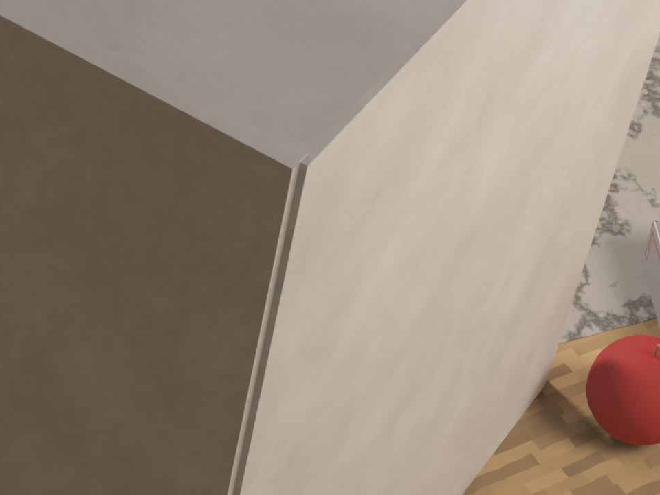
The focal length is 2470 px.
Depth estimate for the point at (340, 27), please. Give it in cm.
104 cm.

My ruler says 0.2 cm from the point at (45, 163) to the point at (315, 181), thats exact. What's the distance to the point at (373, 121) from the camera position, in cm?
102.8 cm.

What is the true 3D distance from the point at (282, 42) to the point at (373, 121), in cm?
5 cm.

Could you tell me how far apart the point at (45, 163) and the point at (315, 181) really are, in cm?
0.2 cm can't be right. It looks like about 12.7 cm.

